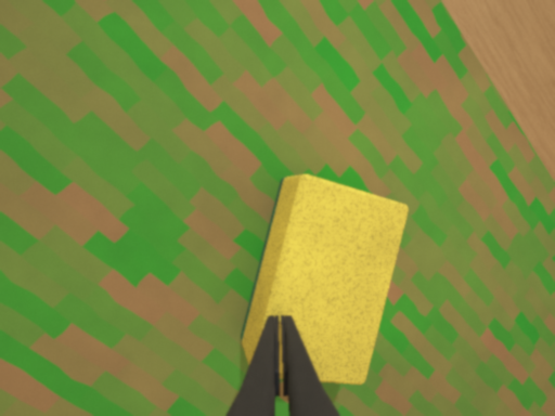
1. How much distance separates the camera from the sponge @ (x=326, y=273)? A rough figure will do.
Looks like 15 centimeters.
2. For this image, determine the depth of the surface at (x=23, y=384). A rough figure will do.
Its depth is about 15 centimeters.
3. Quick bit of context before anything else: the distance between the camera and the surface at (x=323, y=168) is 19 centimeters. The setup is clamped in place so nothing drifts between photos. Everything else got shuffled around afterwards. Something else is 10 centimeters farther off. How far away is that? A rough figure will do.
Going by the figure you gave, it's 29 centimeters.
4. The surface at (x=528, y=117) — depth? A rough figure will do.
It's 145 centimeters away.
